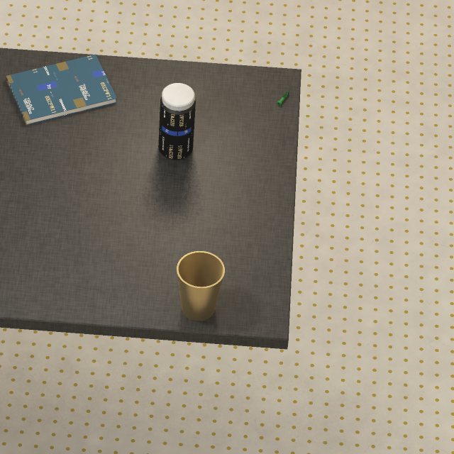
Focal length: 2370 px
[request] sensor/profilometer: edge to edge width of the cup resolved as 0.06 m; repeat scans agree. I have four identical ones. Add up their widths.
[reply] 0.24 m
